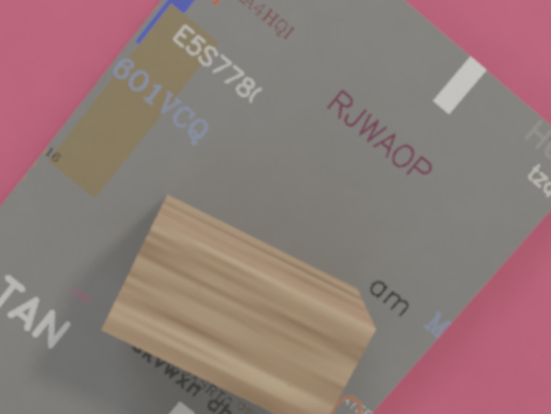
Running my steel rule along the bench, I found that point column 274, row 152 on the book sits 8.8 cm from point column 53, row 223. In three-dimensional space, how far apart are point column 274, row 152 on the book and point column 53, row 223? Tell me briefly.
That's given as 8.8 cm.
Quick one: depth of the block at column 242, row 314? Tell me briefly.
It's 36.3 cm away.
